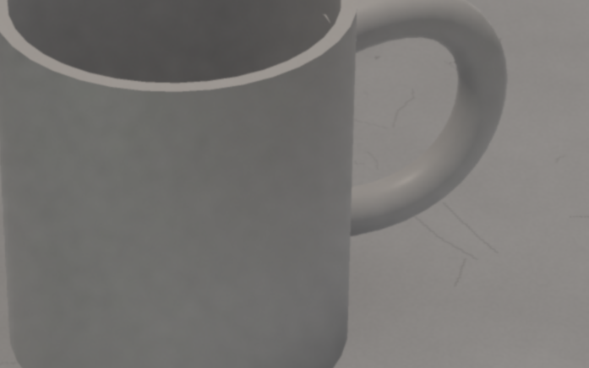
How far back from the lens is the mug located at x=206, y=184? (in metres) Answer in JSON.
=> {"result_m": 0.487}
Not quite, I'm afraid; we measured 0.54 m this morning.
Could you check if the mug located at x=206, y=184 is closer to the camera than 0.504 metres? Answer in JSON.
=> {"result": false}
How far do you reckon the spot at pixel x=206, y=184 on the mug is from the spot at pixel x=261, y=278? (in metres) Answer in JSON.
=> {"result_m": 0.028}
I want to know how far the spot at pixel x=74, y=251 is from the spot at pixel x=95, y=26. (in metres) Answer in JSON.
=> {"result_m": 0.064}
